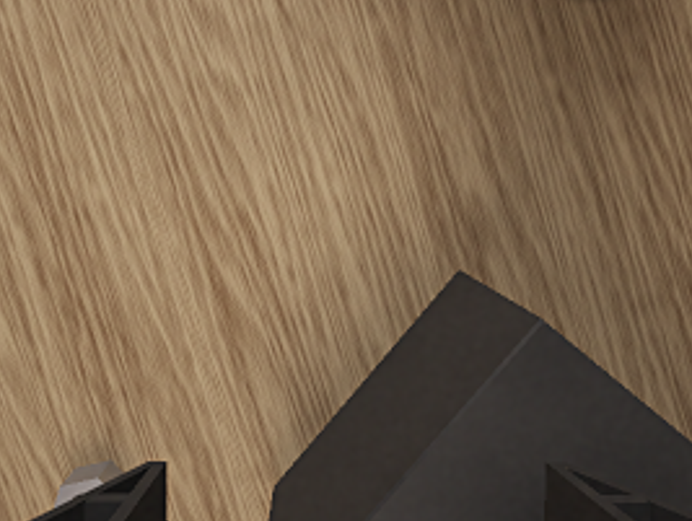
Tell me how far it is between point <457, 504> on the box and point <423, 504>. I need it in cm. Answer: 0.8
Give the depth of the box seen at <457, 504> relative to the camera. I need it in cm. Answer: 14.1
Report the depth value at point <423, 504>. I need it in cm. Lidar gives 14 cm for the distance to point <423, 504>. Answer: 14
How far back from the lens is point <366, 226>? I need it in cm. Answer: 20.6
